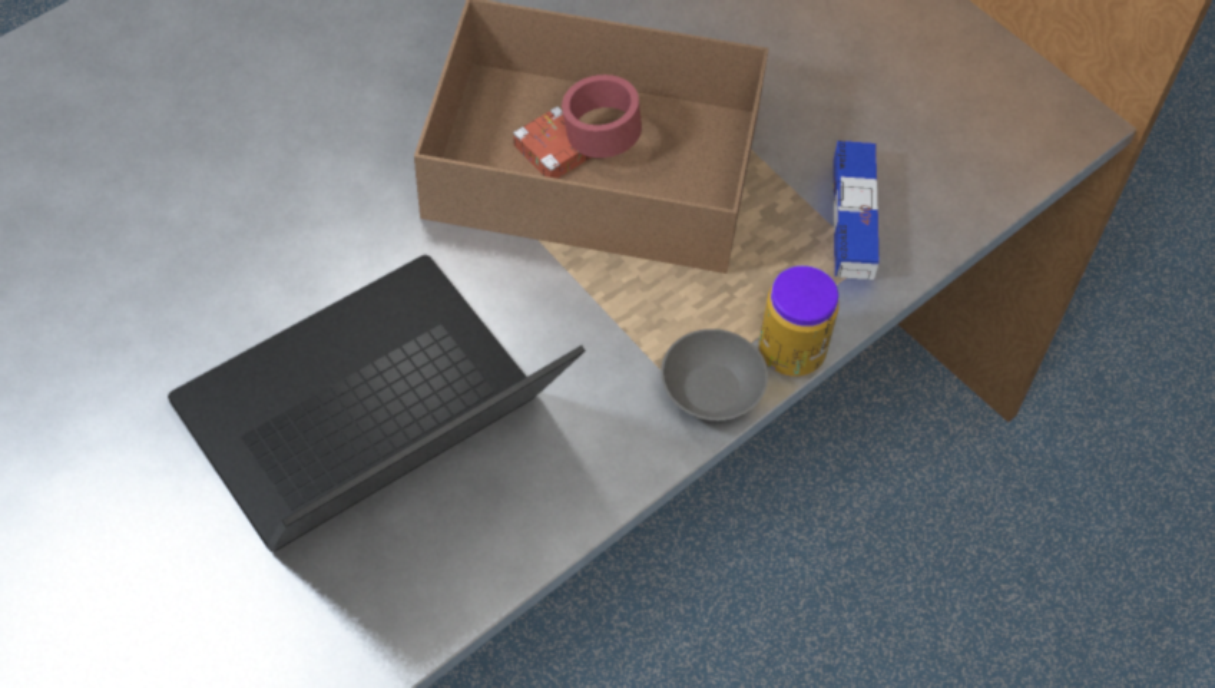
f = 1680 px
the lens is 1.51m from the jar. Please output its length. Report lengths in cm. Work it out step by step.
Distance from the camera ≈ 151.0 cm (given)
Edges: (788, 374), (810, 267)
Size in the image = √((810 − 788)² + (374 − 267)²) = 109 px
Actual size = distance from the camera × size in the image ÷ focal length = 151.0 × 109 ÷ 1680 = 9.8 cm
